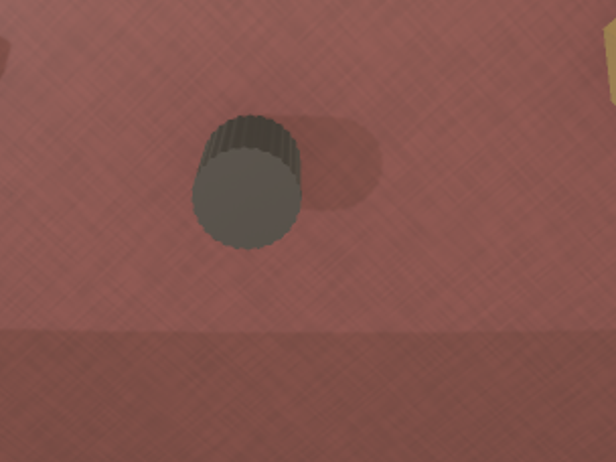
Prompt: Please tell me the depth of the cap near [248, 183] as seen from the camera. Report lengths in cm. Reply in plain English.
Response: That's 20.5 cm.

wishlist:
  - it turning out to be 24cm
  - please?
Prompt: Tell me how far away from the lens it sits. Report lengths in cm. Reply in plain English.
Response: 20.5 cm.

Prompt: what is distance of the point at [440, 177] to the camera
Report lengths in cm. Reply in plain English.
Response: 23.3 cm.

